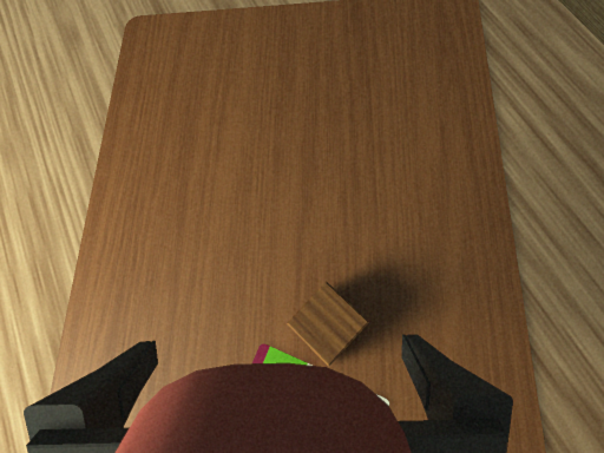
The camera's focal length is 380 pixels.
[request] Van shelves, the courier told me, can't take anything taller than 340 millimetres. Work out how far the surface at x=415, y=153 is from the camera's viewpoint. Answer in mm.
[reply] 269 millimeters, roughly.
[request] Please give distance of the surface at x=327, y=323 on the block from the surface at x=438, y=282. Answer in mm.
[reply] It comes to 82 millimeters.
